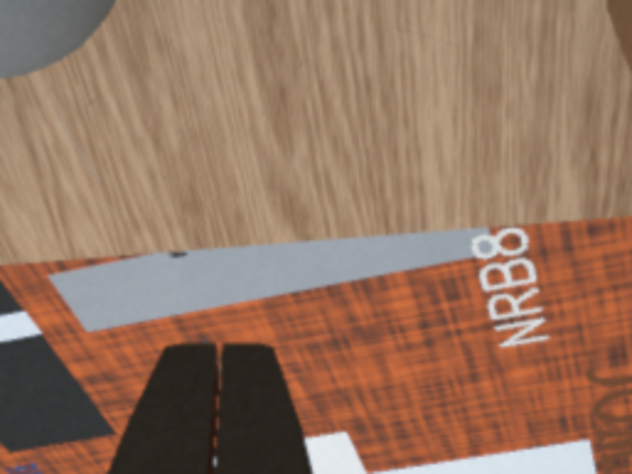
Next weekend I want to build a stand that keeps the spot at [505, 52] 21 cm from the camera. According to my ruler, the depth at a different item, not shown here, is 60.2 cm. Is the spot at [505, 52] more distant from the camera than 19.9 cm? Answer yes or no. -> Yes.
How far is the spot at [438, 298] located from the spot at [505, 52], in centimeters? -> 10.1
